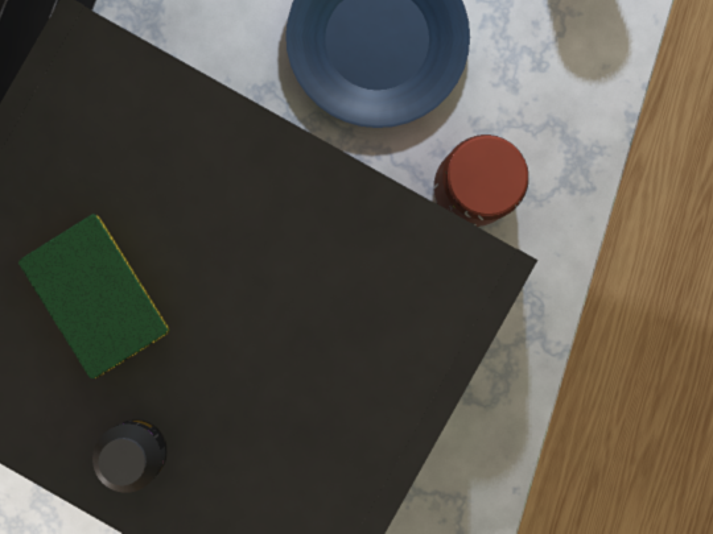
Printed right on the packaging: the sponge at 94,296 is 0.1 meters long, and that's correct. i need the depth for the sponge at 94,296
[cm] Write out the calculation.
Physical size ~ 10.0 cm (your figure)
Endpoints: (57, 237), (130, 355)
Size in pixels = sqrt((130 - 57)**2 + (355 - 237)**2) = 139 px
Focal length ~ 1960 px
Depth = focal length * physical size / size in pixels = 1960 * 10.0 / 139 = 141.0 cm
